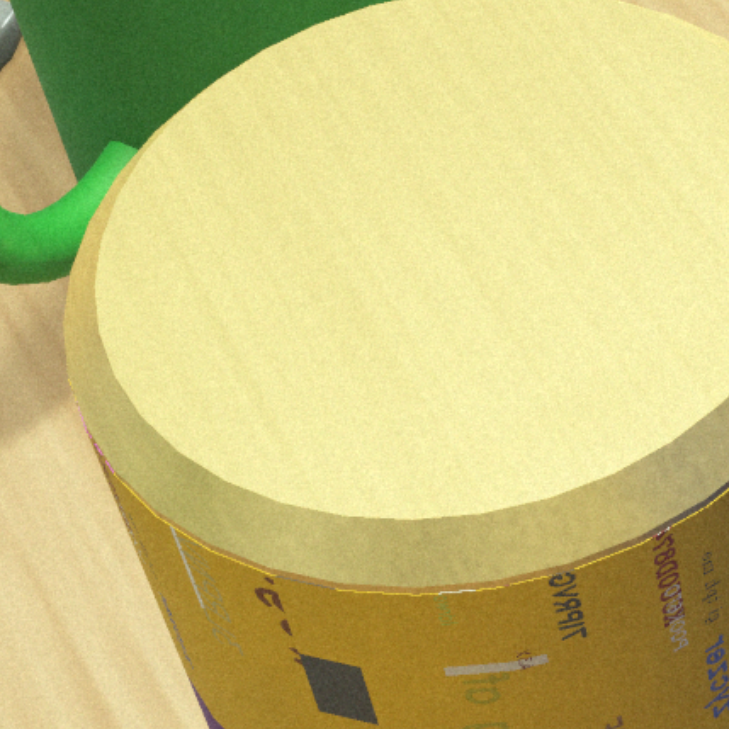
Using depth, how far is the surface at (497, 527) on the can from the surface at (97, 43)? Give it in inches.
6.4 inches.
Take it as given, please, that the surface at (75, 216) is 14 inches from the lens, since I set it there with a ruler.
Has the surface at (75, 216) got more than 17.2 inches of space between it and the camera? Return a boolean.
False
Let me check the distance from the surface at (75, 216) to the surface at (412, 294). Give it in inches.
5.5 inches.
